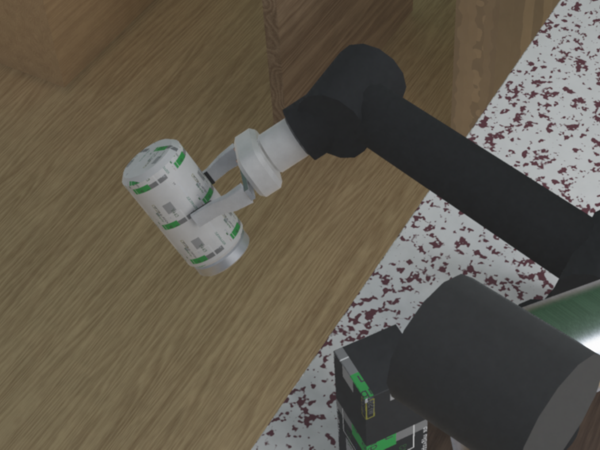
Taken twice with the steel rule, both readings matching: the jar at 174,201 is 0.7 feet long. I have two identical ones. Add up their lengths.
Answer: 1.4 feet.
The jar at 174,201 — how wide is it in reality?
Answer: About 0.3 feet.
